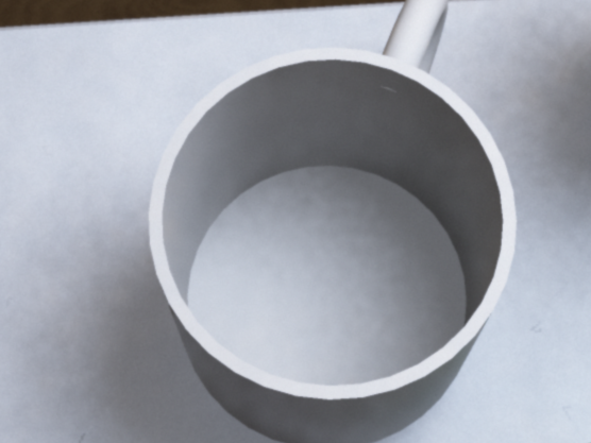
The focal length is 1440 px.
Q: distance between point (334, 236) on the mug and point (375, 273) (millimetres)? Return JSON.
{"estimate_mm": 16}
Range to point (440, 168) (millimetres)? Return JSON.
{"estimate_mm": 376}
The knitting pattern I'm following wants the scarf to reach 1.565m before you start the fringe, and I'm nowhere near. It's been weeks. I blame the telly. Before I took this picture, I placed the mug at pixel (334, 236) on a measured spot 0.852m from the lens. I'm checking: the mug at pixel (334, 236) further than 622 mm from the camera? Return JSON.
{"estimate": true}
